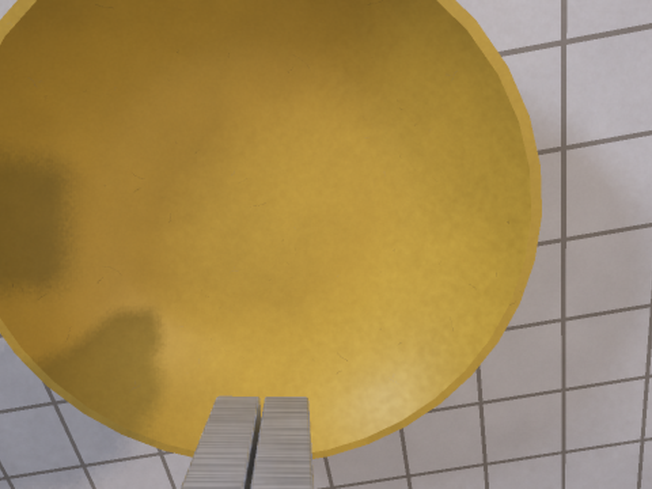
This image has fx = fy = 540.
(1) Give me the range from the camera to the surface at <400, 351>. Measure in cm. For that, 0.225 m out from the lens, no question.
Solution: 22.5 cm
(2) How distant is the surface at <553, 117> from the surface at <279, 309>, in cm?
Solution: Around 13.4 cm
